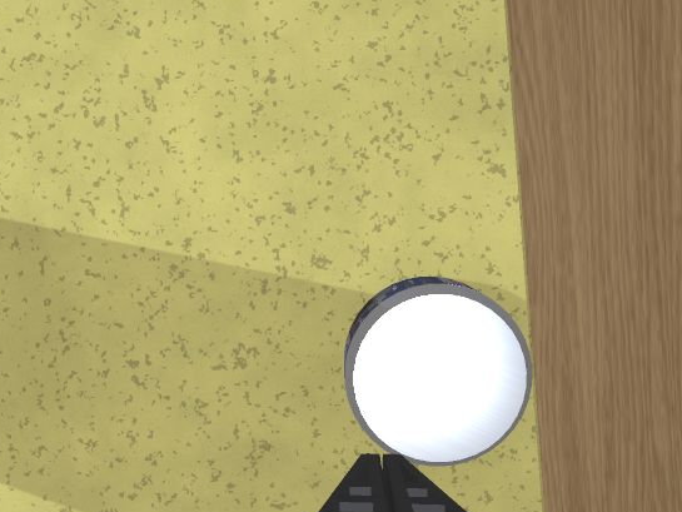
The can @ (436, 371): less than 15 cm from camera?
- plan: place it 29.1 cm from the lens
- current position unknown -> no
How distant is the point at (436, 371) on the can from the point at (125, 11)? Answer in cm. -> 22.9
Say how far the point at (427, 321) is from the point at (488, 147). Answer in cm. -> 9.4
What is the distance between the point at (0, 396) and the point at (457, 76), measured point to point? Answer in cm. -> 28.9
